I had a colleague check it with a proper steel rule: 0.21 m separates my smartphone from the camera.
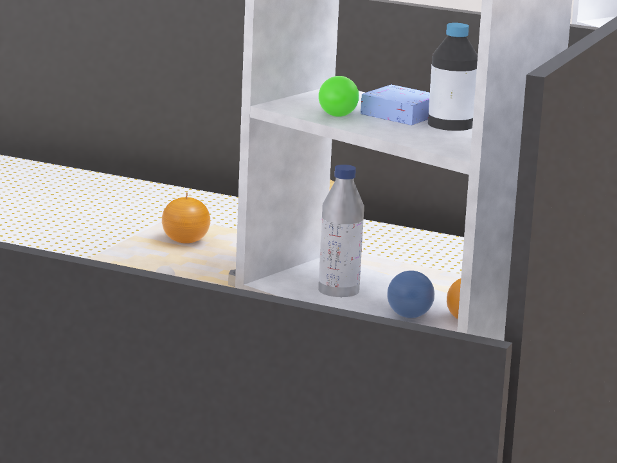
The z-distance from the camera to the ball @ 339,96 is 2.6 m.
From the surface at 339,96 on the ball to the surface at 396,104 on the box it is 0.08 m.
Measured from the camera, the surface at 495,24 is 2.39 m away.
